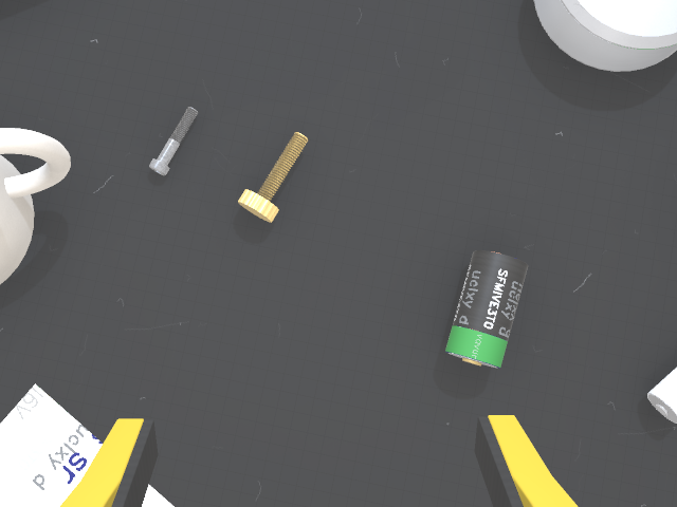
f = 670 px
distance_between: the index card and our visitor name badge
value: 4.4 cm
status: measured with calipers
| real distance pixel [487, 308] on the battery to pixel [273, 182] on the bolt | 11.6 cm |
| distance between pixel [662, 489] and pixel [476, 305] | 12.7 cm |
